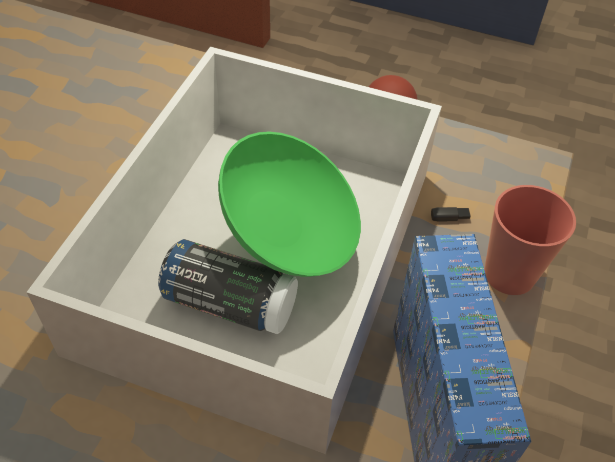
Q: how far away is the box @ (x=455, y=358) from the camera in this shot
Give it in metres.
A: The box @ (x=455, y=358) is at a depth of 0.572 m.
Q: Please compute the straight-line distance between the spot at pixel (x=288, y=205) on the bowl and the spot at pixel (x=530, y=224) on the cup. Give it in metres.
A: The distance from the spot at pixel (x=288, y=205) on the bowl to the spot at pixel (x=530, y=224) on the cup is 0.277 m.
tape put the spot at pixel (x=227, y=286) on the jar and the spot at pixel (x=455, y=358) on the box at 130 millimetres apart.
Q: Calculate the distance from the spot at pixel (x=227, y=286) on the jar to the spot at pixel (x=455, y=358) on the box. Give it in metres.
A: The Euclidean distance from the spot at pixel (x=227, y=286) on the jar to the spot at pixel (x=455, y=358) on the box measures 0.13 m.
